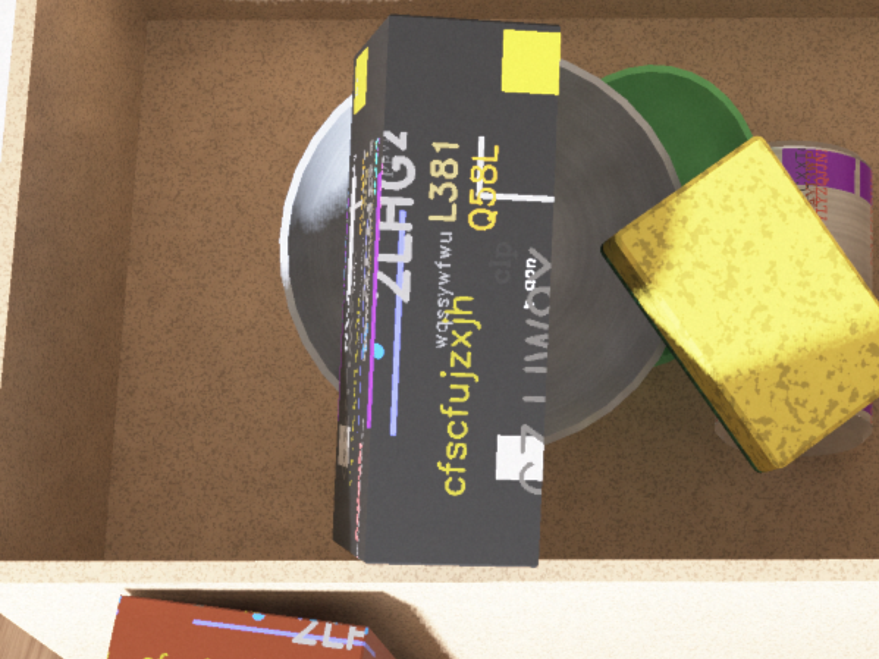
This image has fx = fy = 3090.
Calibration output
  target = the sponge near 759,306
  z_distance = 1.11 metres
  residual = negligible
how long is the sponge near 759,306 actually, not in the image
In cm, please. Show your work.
Distance from the camera: about 111.0 cm (given)
Edges: (678, 190), (842, 423)
Size in pixels = sqrt((842 - 678)^2 + (423 - 190)^2) = 285 px
True size = distance from the camera * size in pixels / focal length = 111.0 * 285 / 3090 = 10.2 cm
